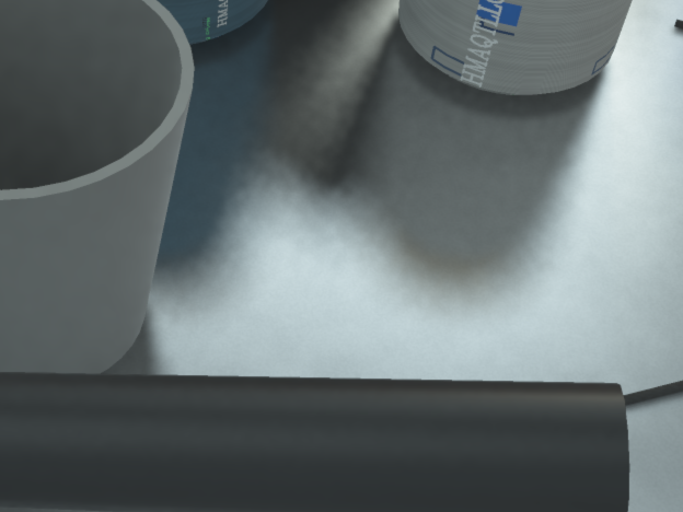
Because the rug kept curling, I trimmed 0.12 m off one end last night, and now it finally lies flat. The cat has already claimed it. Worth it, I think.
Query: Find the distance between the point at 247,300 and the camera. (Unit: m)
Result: 0.364
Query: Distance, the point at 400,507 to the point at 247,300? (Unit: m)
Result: 0.191
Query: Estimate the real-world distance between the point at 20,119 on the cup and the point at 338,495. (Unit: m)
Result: 0.201
